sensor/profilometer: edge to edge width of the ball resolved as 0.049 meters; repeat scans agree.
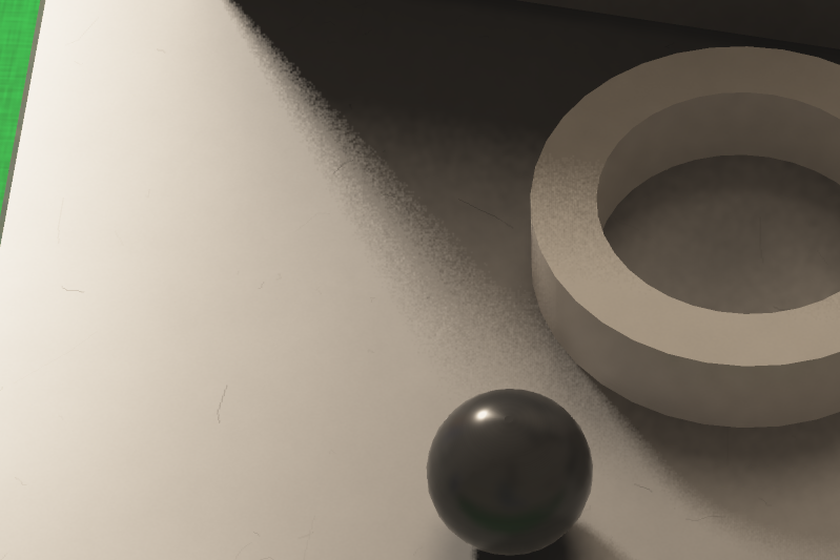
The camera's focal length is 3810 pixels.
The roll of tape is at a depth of 1.166 meters.
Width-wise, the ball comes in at 0.049 meters.
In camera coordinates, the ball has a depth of 1.113 meters.
